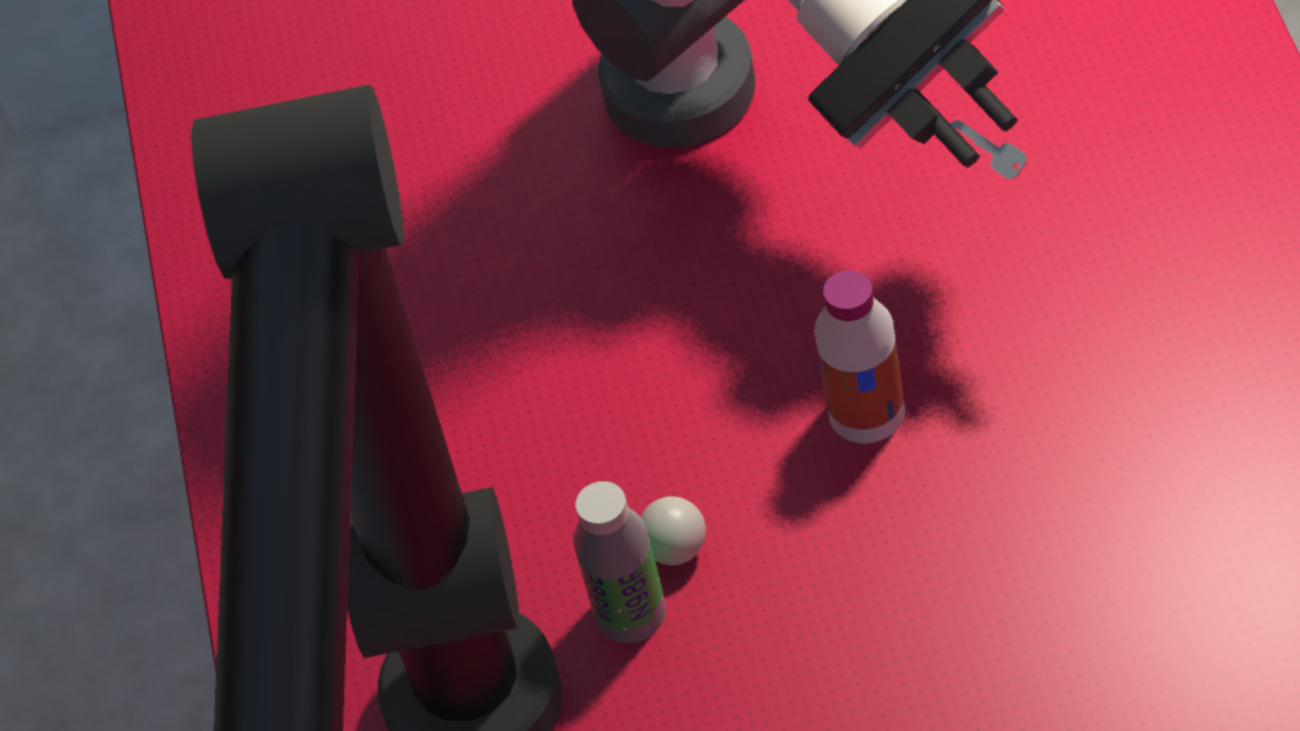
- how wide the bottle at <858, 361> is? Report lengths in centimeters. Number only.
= 5
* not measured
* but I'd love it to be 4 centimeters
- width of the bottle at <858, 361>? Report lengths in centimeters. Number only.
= 5
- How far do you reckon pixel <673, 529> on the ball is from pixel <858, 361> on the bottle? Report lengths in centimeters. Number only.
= 16
